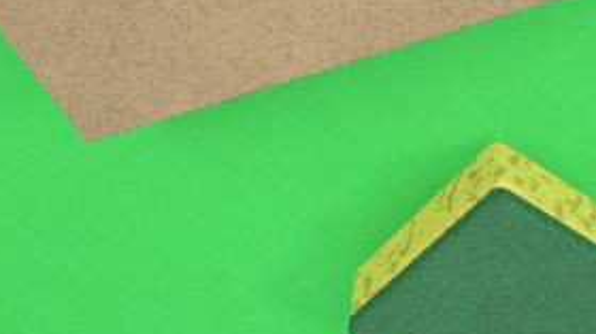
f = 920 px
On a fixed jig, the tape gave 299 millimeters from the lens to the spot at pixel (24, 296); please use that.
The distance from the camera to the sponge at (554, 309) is 237 millimeters.
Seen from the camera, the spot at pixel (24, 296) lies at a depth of 299 millimeters.
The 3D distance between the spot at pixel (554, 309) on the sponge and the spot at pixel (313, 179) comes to 73 millimeters.
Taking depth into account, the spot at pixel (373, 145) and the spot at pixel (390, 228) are 30 millimeters apart.
